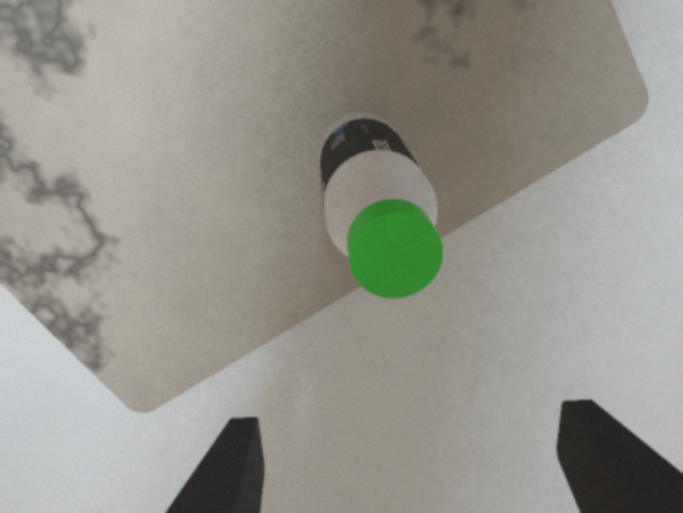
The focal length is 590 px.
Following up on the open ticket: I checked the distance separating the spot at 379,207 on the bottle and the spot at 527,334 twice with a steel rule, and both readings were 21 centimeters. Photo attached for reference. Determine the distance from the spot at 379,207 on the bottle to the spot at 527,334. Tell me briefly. The stated value is 21 centimeters.
